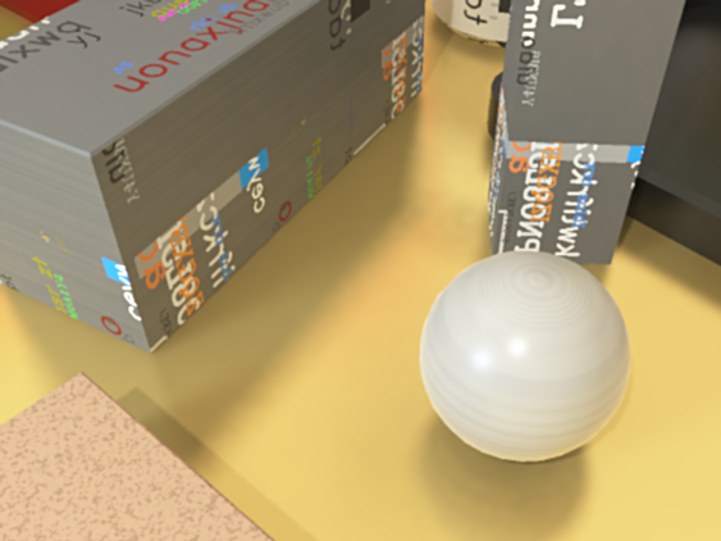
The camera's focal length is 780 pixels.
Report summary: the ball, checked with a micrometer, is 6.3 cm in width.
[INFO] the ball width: 6.3 cm.
